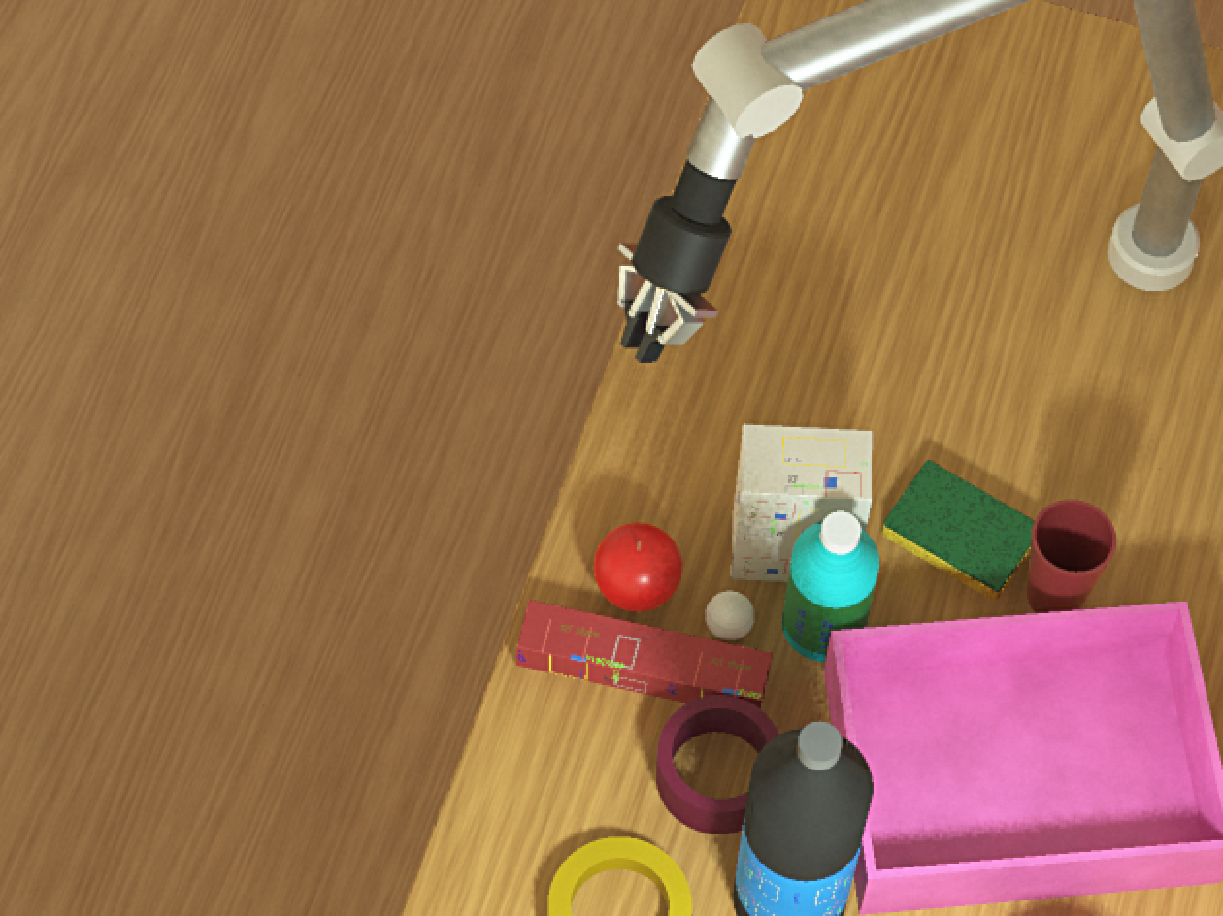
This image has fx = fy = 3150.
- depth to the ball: 2.5 metres
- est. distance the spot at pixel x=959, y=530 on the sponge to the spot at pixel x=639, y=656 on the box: 0.3 metres
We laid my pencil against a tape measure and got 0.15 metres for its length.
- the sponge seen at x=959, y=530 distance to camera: 2.6 metres
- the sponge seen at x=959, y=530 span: 0.1 metres
